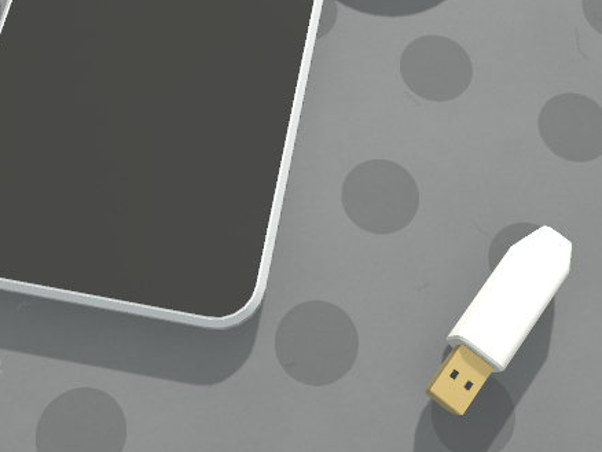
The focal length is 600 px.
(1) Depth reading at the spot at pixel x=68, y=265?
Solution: 12.6 cm
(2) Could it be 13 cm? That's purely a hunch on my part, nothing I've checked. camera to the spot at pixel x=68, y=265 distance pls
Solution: 12.6 cm
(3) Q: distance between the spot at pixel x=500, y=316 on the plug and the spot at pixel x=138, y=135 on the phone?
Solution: 8.6 cm
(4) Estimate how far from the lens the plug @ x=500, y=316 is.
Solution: 12.3 cm
